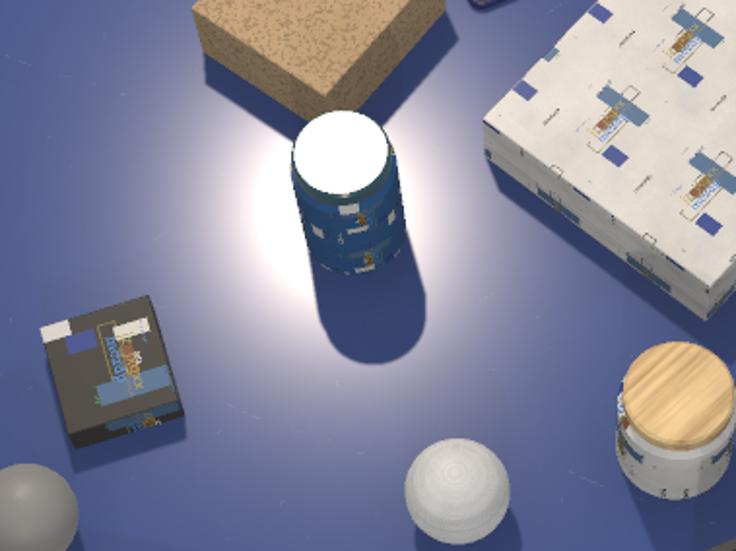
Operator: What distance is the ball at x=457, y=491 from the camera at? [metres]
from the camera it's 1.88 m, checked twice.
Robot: The depth is 1.88 m.
